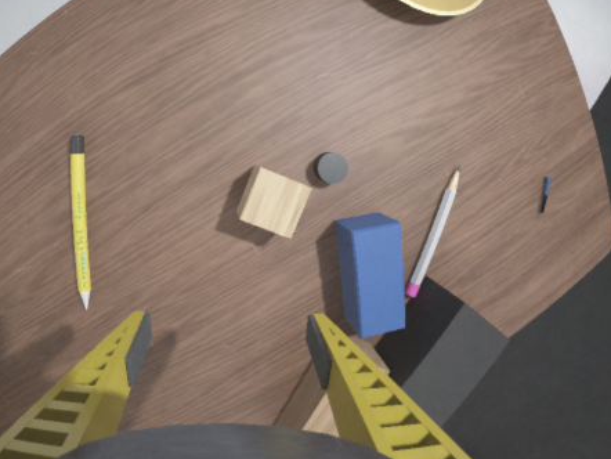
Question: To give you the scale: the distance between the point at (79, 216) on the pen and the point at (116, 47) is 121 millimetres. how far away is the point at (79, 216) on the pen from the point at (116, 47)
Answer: 121 millimetres

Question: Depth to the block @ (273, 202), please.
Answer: 244 millimetres

